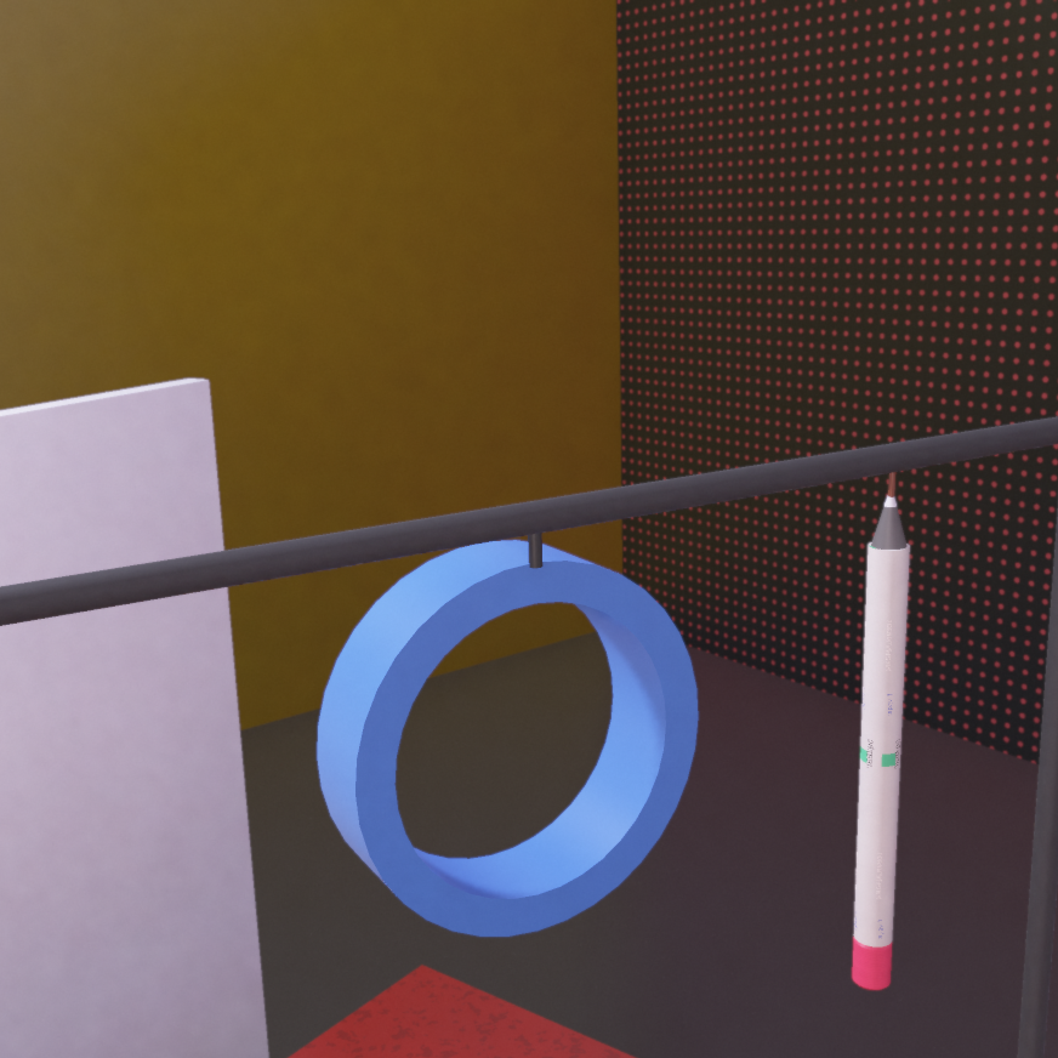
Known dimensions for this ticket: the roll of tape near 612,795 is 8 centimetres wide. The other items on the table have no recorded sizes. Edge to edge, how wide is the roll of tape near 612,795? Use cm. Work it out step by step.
Physical span = 8.0 cm (your figure)
No estimate is needed, so the answer is 8.0 cm.
